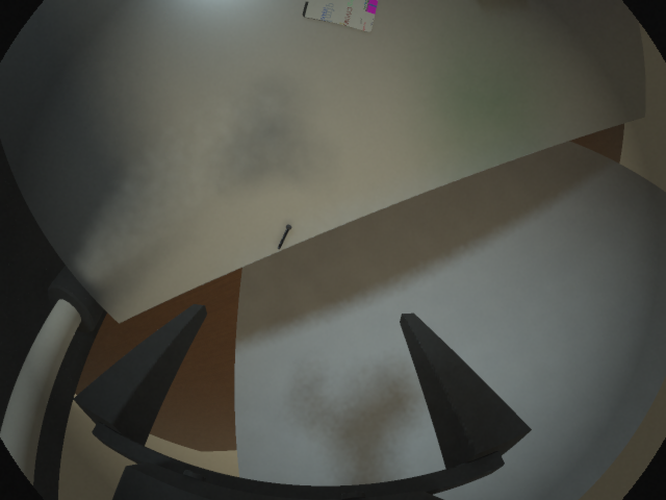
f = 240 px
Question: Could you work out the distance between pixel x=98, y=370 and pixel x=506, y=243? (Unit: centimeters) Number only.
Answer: 311.7

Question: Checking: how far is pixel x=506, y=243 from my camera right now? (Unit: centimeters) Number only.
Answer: 50

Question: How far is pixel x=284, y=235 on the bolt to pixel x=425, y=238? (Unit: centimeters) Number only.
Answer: 50.8

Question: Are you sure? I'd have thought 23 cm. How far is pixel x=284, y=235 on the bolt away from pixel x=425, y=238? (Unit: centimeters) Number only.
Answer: 50.8

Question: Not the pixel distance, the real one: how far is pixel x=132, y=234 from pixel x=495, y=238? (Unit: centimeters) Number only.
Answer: 71.7

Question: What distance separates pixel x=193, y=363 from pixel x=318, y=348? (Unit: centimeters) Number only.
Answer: 152.8

